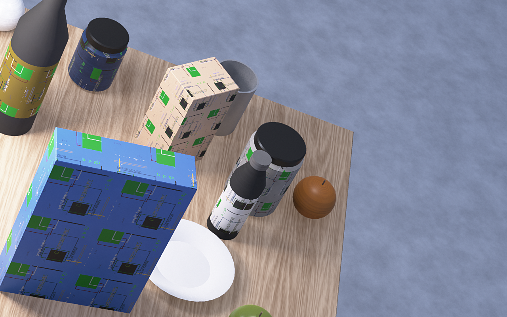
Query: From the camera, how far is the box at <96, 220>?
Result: Roughly 210 cm.
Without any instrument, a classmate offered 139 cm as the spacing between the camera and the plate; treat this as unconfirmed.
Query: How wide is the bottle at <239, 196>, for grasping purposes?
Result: About 5 cm.
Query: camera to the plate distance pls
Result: Looks like 236 cm.
